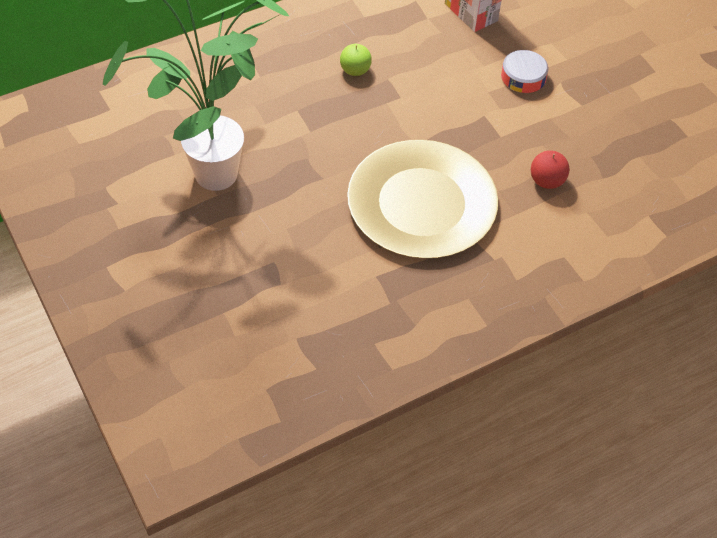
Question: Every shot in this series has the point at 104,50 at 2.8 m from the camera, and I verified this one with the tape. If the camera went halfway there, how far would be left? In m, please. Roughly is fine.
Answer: 1.4 m

